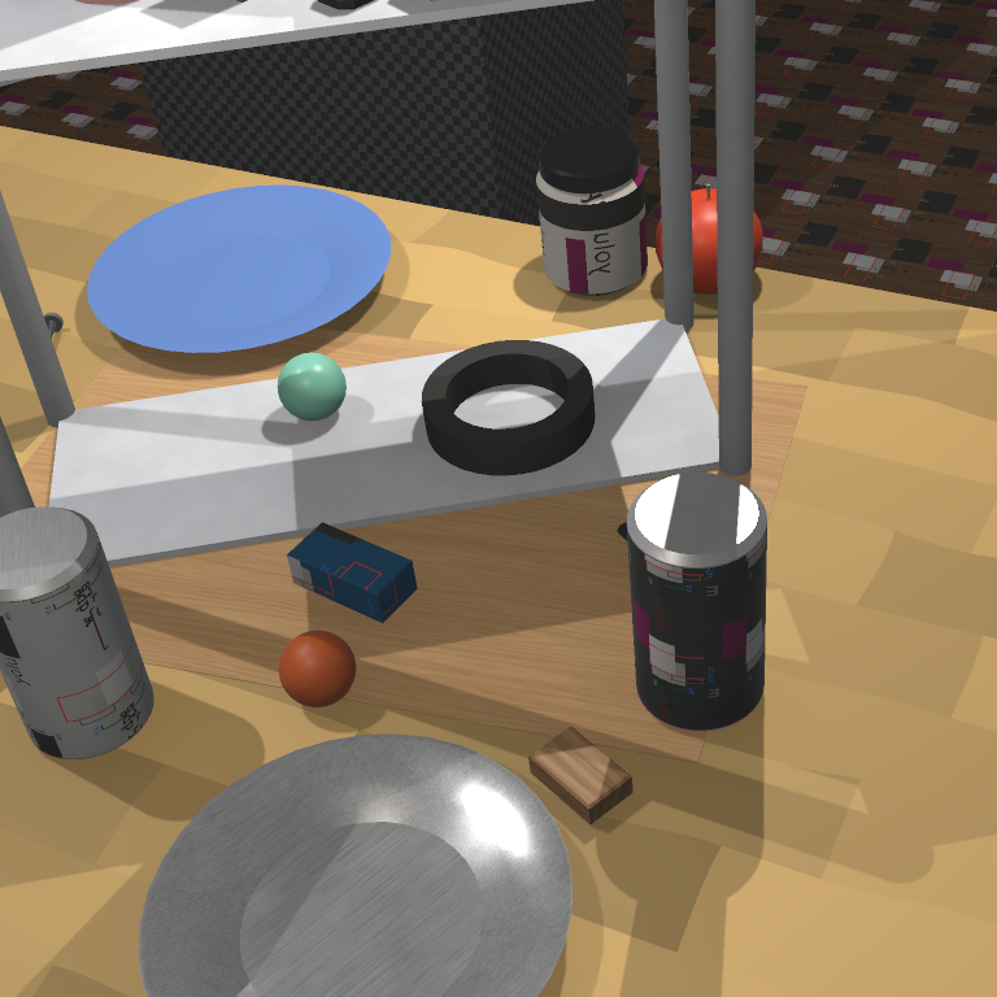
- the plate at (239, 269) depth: 1159 mm
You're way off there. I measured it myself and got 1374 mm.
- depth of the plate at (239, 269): 1374 mm
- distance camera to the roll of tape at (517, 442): 1124 mm
